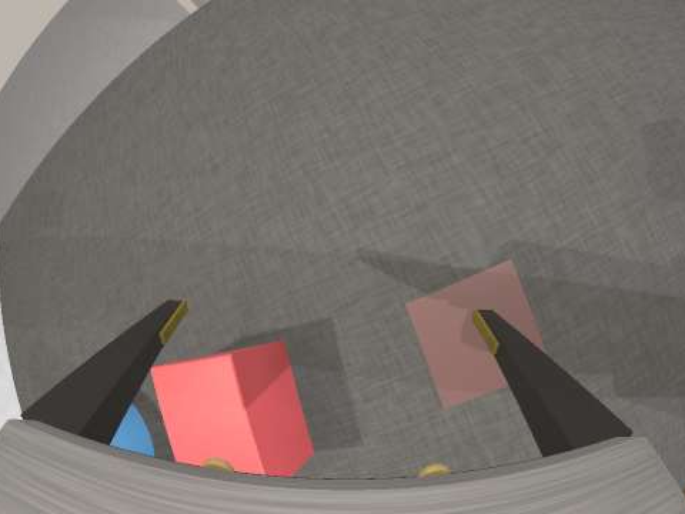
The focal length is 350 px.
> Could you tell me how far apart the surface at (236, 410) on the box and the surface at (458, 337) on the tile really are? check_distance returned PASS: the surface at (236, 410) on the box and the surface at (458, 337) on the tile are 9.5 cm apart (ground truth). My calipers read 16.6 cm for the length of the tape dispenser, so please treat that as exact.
Straight line: 9.5 cm.
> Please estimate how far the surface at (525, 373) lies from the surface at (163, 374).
13.3 cm
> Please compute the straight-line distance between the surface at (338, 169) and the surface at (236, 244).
6.6 cm
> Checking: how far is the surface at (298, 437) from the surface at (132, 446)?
11.8 cm
